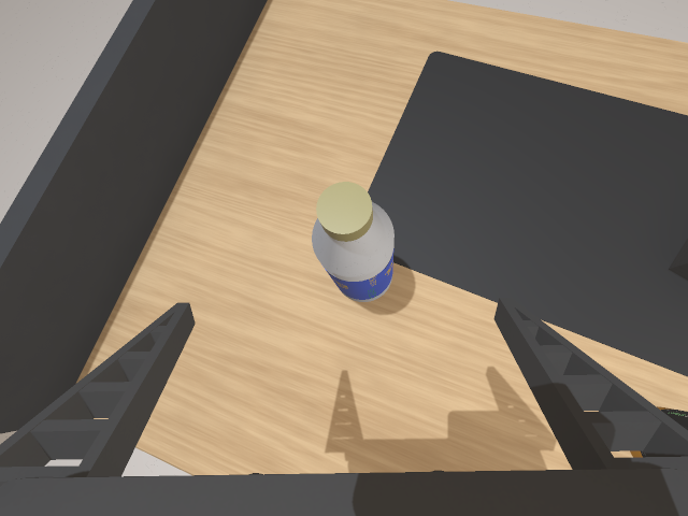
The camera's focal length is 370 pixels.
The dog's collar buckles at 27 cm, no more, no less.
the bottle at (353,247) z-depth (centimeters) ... 21.7
